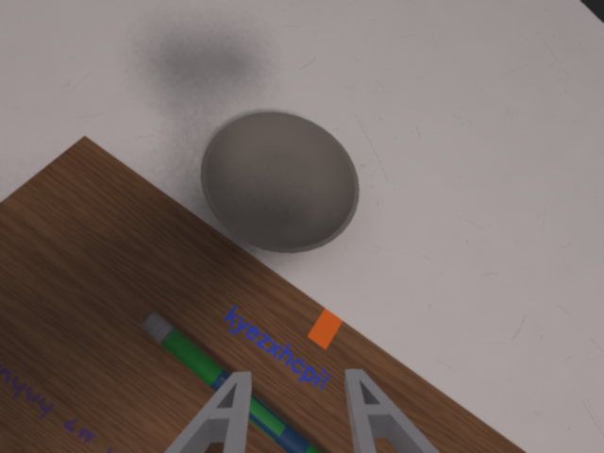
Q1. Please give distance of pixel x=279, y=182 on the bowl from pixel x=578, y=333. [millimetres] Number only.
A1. 221

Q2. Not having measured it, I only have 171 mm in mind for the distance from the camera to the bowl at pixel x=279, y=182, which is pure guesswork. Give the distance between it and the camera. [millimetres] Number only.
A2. 263

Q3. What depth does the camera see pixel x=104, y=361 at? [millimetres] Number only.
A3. 204

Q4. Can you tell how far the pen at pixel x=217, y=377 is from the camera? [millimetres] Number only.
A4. 204

